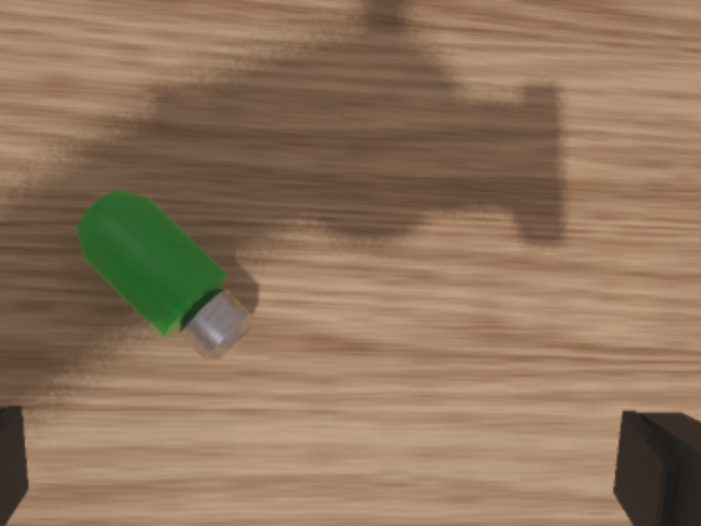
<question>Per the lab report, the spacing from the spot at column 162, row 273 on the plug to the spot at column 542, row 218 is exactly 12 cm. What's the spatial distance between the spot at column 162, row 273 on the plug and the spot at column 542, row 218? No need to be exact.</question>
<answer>12 cm</answer>
